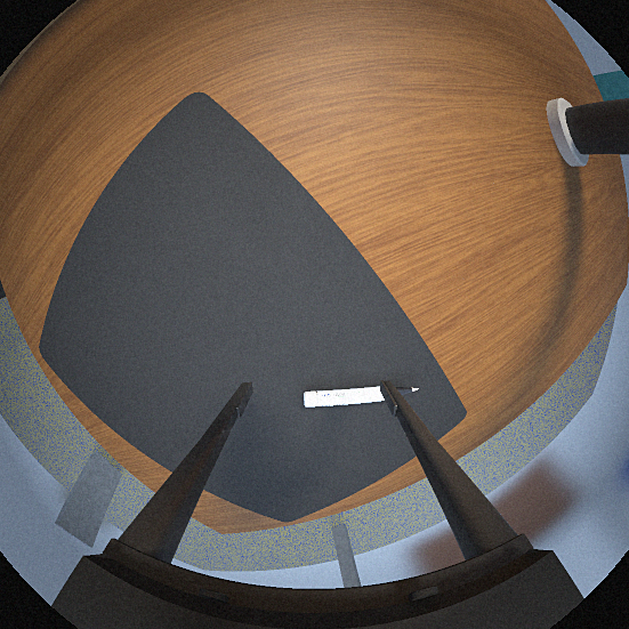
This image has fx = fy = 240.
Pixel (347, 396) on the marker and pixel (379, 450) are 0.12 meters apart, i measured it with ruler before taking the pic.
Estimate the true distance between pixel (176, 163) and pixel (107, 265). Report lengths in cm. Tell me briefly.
The distance from pixel (176, 163) to pixel (107, 265) is 10.3 cm.
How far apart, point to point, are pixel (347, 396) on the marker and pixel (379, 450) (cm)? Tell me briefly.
Between pixel (347, 396) on the marker and pixel (379, 450), the distance is 12 cm.
